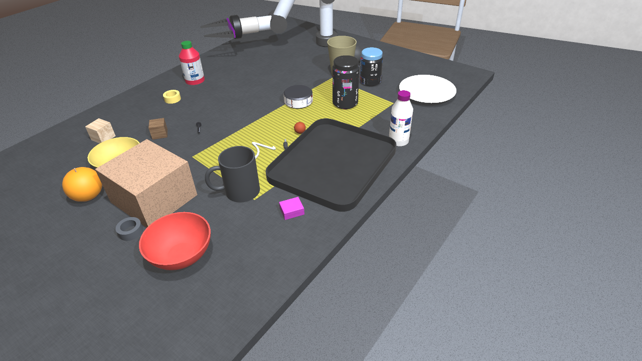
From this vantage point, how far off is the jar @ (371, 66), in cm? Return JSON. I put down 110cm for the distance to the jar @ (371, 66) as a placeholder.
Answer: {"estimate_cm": 130}
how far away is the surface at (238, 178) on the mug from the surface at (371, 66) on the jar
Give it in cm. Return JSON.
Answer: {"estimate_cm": 59.9}
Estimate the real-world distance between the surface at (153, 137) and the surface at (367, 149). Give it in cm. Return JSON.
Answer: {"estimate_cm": 57}
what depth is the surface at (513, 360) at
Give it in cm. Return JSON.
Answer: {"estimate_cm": 161.5}
